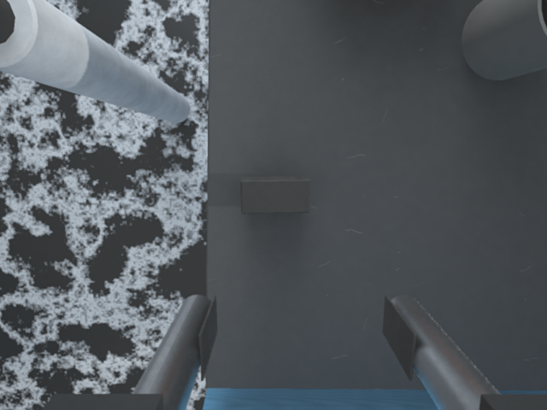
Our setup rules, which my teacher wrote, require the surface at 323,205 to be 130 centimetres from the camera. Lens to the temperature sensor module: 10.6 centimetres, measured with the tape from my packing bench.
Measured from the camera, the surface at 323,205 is 38.5 centimetres away.
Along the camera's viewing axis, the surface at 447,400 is 8.2 centimetres out.
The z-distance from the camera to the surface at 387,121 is 37.3 centimetres.
